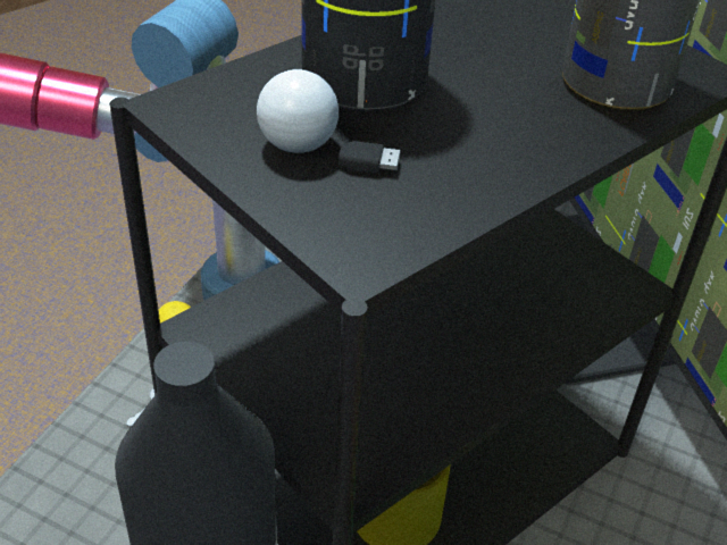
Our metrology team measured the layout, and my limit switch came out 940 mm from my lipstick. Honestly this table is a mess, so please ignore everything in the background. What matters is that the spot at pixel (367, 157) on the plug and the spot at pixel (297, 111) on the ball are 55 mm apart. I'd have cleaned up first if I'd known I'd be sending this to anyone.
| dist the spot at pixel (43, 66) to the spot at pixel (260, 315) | 609 mm |
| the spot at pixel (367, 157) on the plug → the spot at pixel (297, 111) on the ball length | 55 mm |
